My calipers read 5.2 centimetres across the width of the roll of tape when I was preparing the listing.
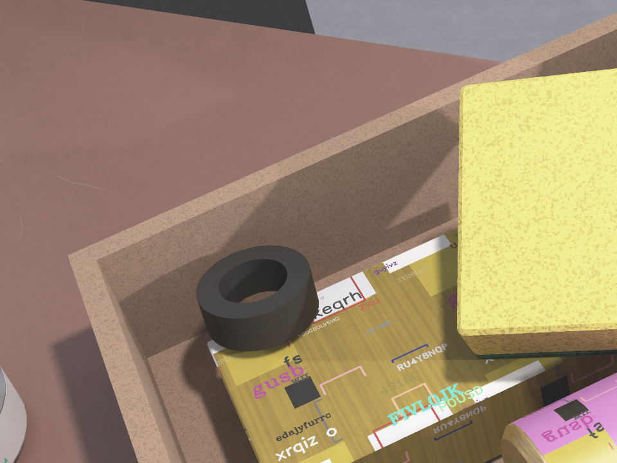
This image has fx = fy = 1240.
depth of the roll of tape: 54.2 centimetres
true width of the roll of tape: 5.2 centimetres
